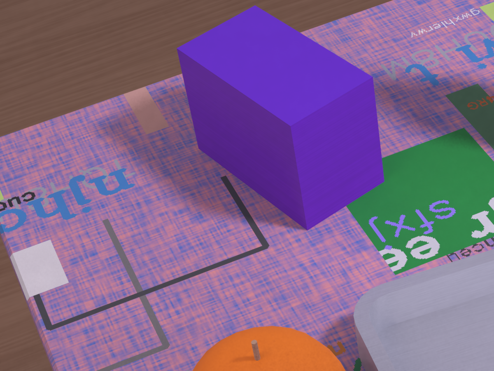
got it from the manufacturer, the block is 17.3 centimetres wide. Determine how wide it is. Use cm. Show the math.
Physical size = 17.3 cm (given)
There's nothing to calculate: the width is 17.3 cm.
